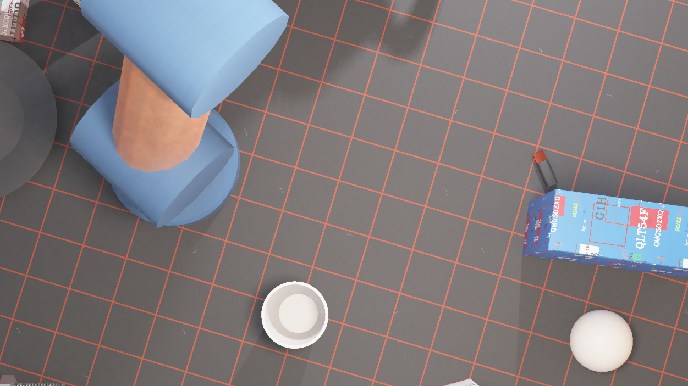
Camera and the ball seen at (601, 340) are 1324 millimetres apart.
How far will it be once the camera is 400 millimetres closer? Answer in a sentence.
That comes to 924 millimetres.
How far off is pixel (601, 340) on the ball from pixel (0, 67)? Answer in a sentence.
It comes to 695 millimetres.
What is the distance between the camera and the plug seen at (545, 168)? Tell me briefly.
Depth: 1392 millimetres.
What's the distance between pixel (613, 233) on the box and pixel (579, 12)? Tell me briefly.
313 millimetres
